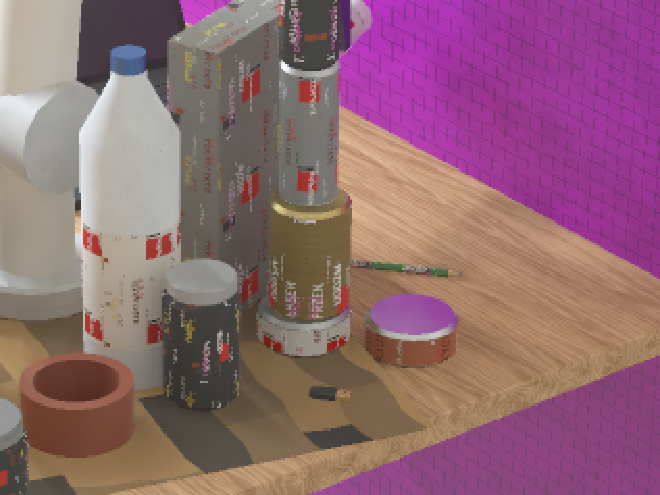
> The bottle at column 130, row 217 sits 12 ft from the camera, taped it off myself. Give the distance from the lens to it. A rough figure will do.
12 ft
